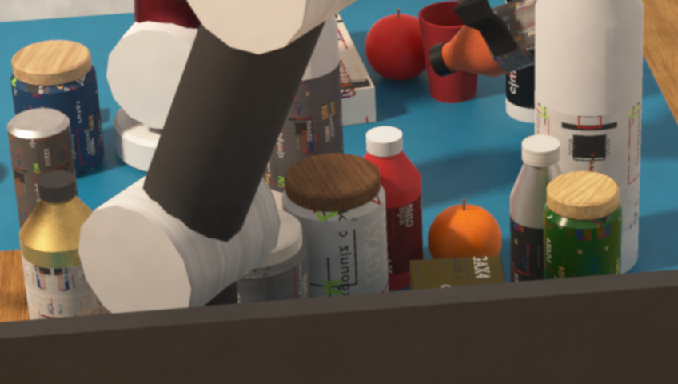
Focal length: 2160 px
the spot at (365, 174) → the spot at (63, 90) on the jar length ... 1.2 feet
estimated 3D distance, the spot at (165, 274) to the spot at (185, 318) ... 0.4 feet
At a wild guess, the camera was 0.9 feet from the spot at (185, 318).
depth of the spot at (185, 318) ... 4.4 feet
